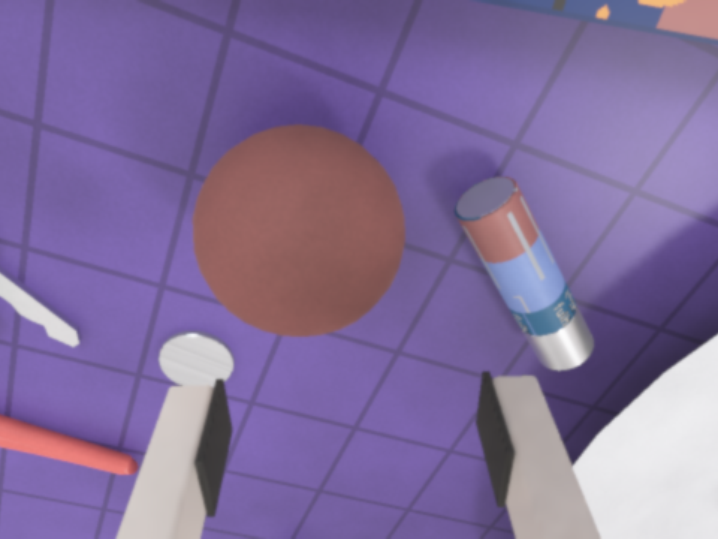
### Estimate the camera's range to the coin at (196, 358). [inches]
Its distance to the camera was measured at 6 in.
6

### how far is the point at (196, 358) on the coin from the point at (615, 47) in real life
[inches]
5

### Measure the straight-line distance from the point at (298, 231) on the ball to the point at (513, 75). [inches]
2

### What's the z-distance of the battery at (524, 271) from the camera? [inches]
5

